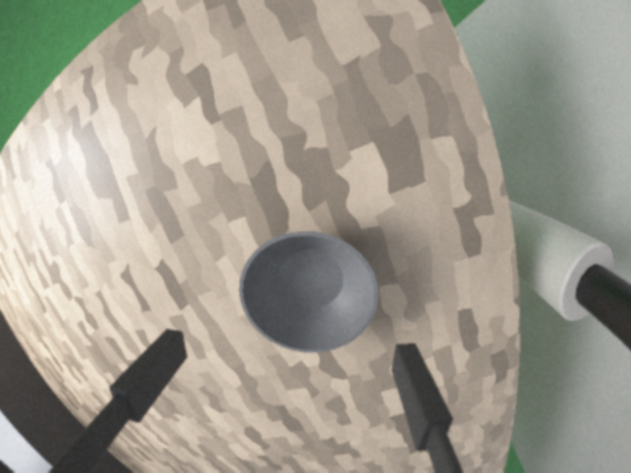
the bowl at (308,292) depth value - 24 cm
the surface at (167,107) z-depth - 20.3 cm
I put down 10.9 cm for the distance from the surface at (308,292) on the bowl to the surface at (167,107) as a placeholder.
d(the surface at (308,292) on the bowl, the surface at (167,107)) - 19.4 cm
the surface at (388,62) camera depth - 18.4 cm
